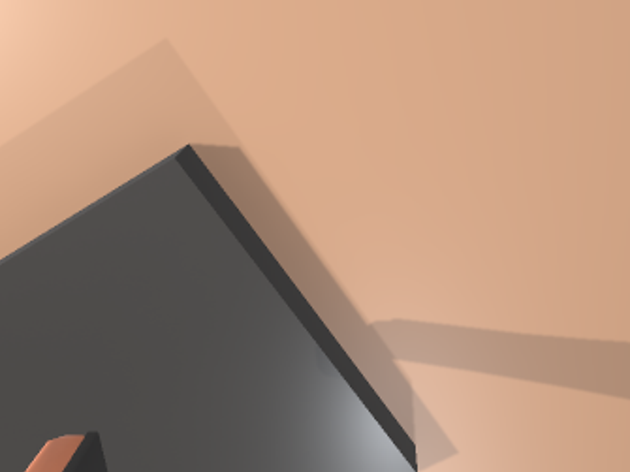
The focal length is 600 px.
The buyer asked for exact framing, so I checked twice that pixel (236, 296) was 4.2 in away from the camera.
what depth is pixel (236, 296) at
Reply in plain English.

According to the information above, 4.2 in.

